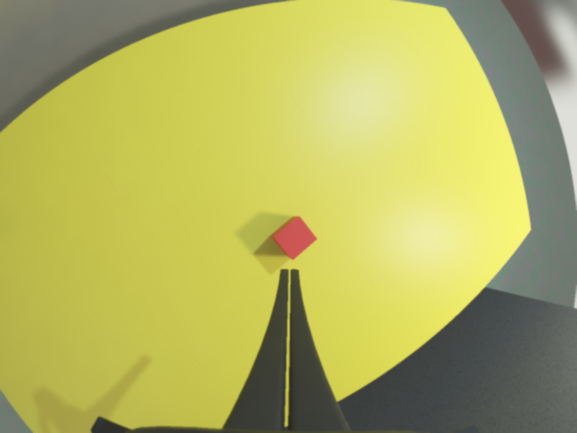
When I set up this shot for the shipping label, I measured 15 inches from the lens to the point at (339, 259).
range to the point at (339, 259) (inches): 15
